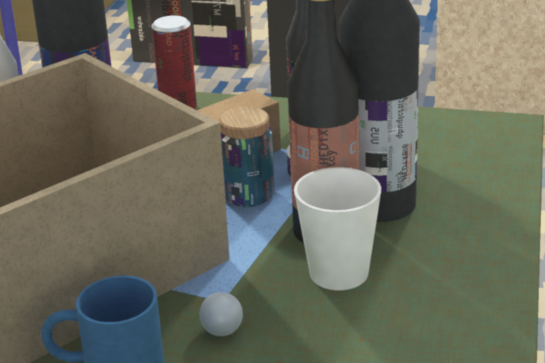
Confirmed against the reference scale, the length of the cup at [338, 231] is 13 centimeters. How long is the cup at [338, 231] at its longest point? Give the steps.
Physical size ~ 13.0 cm, as given
There's nothing to calculate: the length is 13.0 cm.
